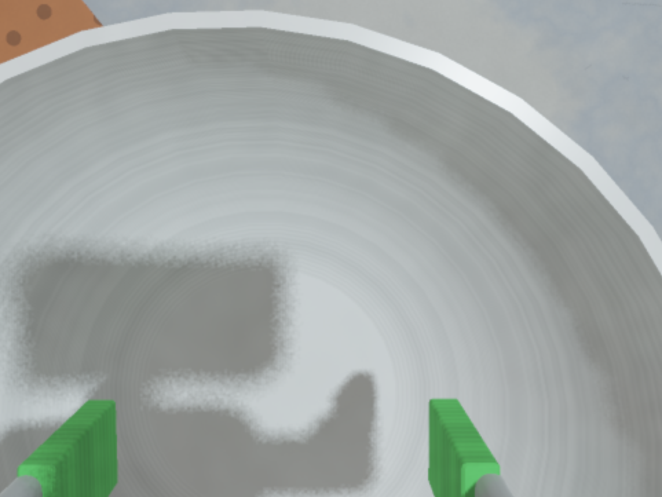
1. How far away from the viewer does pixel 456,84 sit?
I'd estimate 10.3 centimetres.
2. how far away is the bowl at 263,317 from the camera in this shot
17.7 centimetres, roughly.
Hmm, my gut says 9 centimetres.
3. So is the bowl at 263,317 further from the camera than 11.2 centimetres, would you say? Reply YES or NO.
YES
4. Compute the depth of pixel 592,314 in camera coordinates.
The camera is 13.2 centimetres from pixel 592,314.
